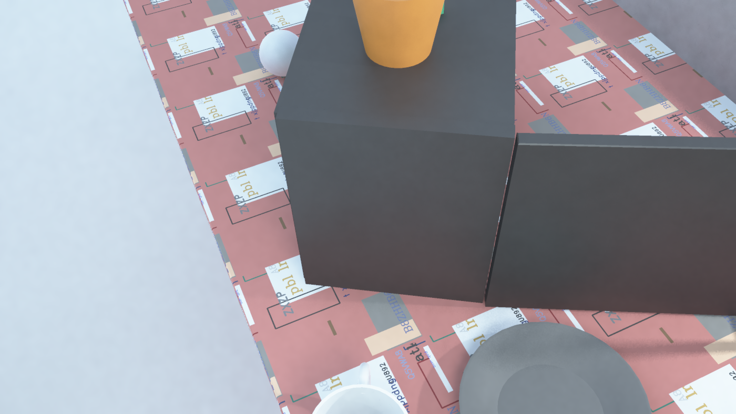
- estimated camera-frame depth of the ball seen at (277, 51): 96.9 centimeters
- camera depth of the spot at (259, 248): 82.1 centimeters
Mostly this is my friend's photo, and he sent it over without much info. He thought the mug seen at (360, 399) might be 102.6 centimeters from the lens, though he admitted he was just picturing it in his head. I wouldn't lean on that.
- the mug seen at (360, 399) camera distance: 63.4 centimeters
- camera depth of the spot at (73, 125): 199 centimeters
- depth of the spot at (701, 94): 97 centimeters
